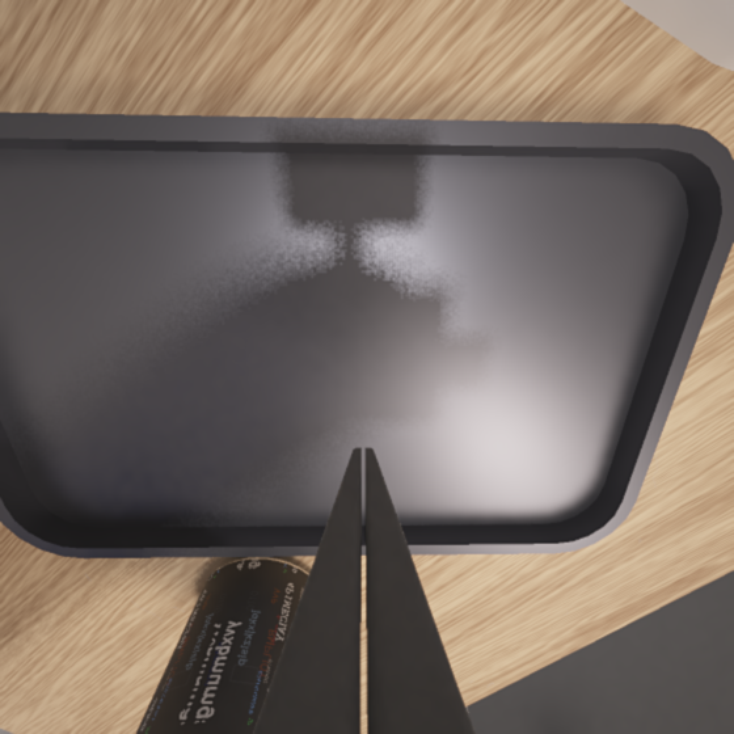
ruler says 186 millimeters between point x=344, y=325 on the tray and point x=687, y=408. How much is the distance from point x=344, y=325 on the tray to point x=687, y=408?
186 millimeters

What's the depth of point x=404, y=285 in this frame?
about 143 millimeters

